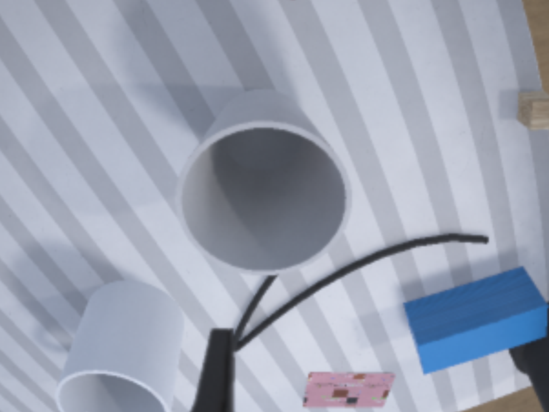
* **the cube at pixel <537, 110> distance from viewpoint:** 28.8 cm
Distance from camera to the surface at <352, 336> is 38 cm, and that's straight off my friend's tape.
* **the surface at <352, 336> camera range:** 38 cm
